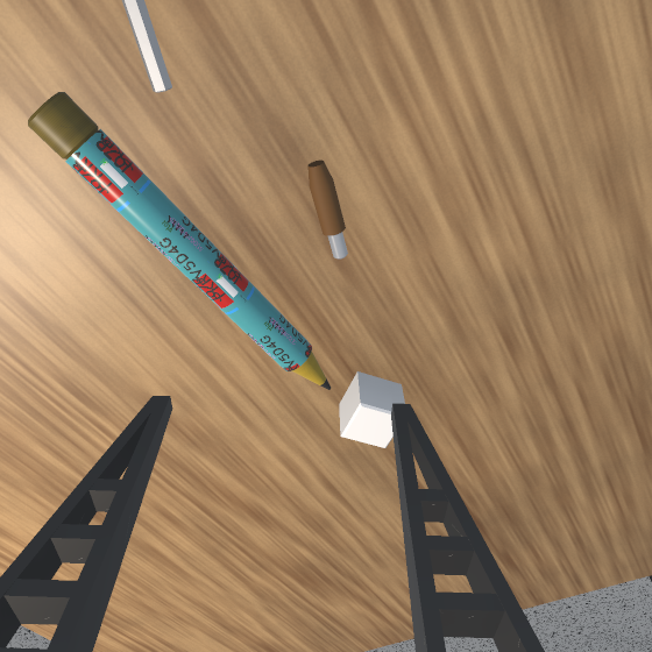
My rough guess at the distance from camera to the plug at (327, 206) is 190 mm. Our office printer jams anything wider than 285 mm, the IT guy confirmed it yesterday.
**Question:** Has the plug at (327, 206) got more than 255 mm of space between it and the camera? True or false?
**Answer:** false

